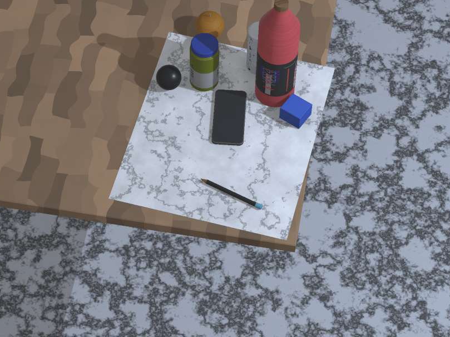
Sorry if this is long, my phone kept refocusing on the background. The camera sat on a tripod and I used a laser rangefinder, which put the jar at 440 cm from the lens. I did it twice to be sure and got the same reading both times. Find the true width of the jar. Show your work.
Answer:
Distance from the camera = 440.0 cm (from the question)
Edges: (189, 62), (218, 62)
Size in the image = 218 - 189 = 29 px
Focal length: about 1550 px
Real size = distance from the camera * size in the image / focal length = 440.0 * 29 / 1550 = 8.2 cm
